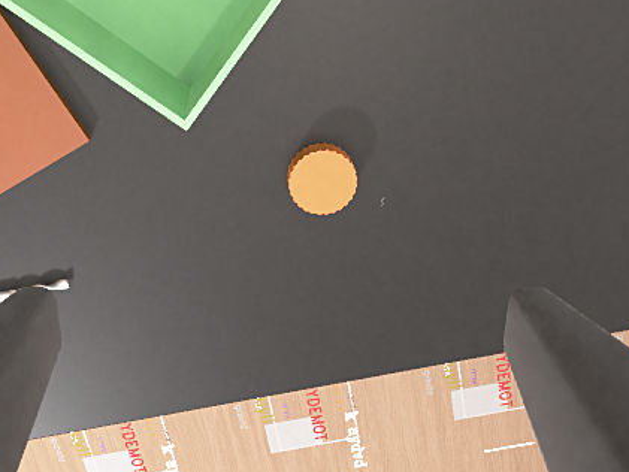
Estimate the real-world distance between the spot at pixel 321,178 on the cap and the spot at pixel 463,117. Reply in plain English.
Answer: The distance is about 8.2 centimeters.
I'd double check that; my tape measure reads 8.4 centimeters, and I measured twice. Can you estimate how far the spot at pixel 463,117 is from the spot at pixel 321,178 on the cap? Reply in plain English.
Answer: According to the information above, 8.4 centimeters.
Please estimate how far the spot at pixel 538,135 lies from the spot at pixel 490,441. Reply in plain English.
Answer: 137 centimeters
